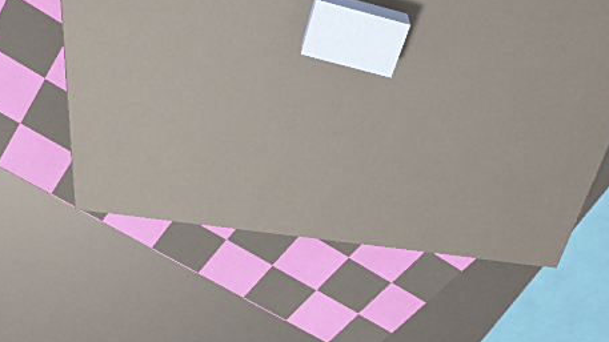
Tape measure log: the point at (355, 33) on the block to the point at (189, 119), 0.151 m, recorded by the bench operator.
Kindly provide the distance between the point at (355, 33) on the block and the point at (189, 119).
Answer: 0.151 m
